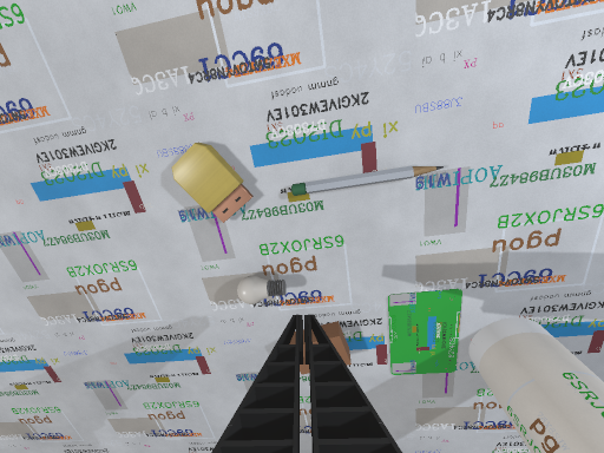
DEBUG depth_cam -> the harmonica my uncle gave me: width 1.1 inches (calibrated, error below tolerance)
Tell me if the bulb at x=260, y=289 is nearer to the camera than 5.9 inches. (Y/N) N
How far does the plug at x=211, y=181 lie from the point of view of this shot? About 6.3 inches from the camera.
